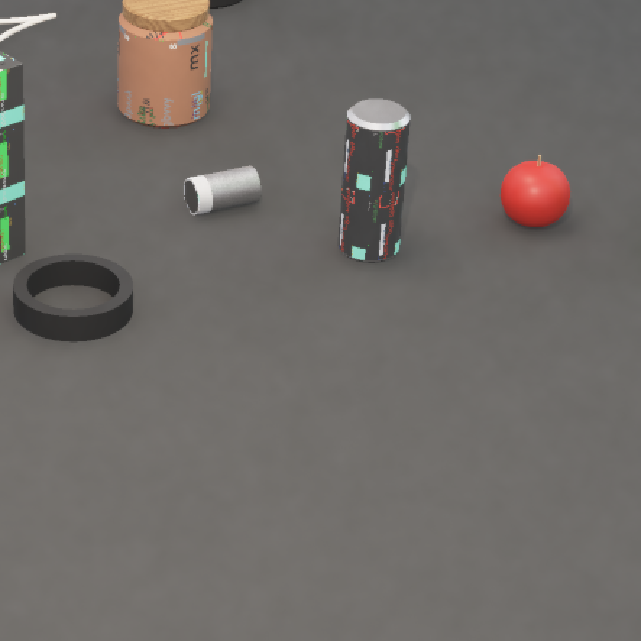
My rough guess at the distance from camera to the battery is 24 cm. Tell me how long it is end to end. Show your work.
Distance: about 204.2 cm
Endpoints: (186, 197), (260, 182)
Span in the image = sqrt((260 - 186)^2 + (197 - 182)^2) = 76 px
Focal length: about 2320 px
Real span = distance * span in the image / focal length = 204.2 * 76 / 2320 = 6.7 cm
